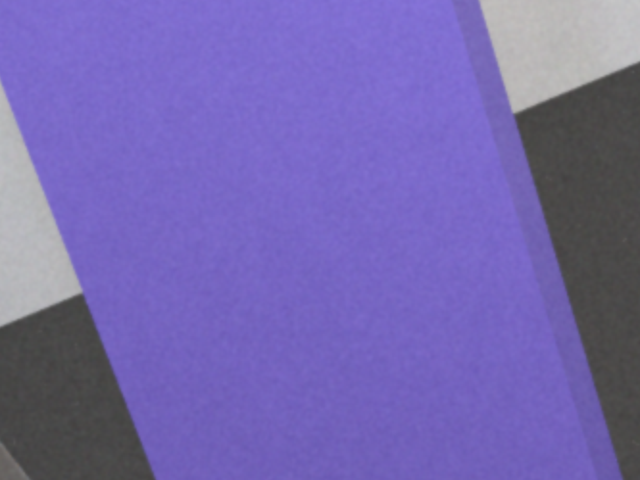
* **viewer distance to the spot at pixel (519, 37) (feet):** 9
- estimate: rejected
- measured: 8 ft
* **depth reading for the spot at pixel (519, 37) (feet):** 8
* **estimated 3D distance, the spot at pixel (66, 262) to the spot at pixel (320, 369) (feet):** 4
